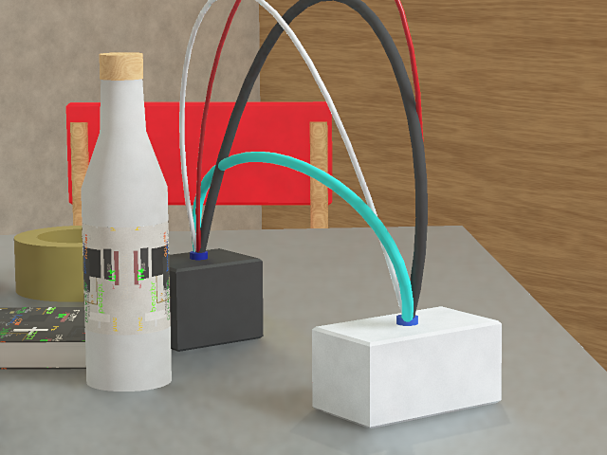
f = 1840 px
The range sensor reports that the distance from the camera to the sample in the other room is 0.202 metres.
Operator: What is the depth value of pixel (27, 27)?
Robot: 4.966 metres.
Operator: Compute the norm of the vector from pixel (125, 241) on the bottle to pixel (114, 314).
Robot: 0.052 metres.
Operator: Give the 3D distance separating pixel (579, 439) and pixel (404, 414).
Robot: 0.114 metres.
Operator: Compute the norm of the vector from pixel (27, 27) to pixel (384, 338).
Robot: 3.927 metres.
